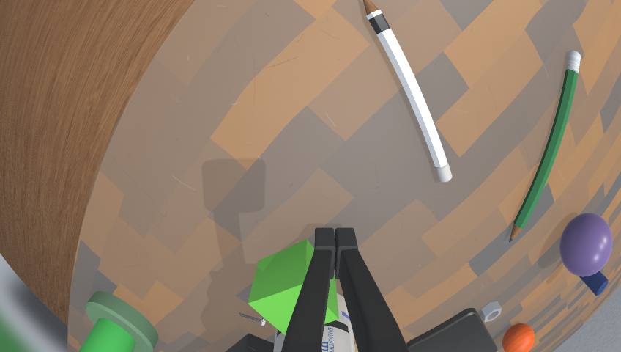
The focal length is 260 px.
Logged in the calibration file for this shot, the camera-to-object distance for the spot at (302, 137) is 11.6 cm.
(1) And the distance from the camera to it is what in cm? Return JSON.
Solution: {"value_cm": 11.6}
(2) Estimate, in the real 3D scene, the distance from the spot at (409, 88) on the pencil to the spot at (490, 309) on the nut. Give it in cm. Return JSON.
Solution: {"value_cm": 19.8}
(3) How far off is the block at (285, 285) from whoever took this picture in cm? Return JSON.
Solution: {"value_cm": 11.2}
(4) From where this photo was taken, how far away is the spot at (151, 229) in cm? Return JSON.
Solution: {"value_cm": 13.8}
